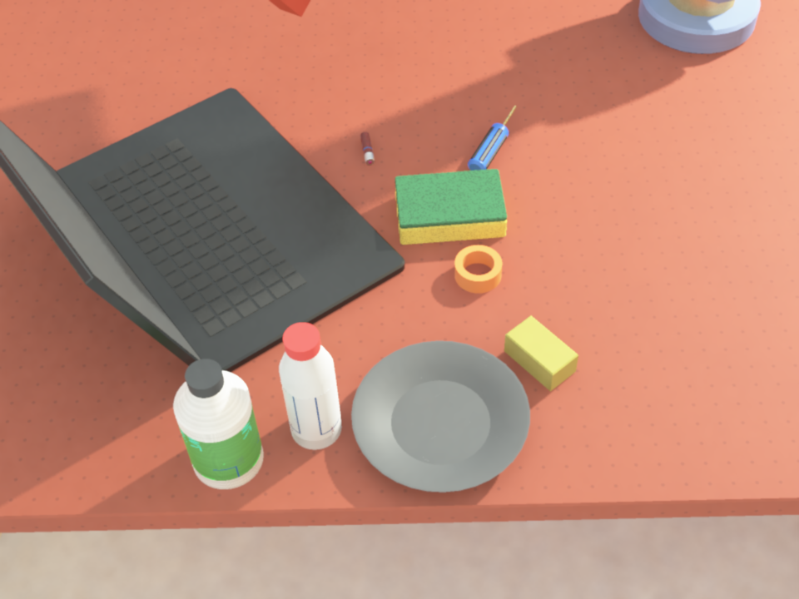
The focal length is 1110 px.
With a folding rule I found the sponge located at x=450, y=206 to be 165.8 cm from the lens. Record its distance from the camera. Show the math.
Depth ≈ 165.8 cm, as given
So the depth is 165.8 cm.
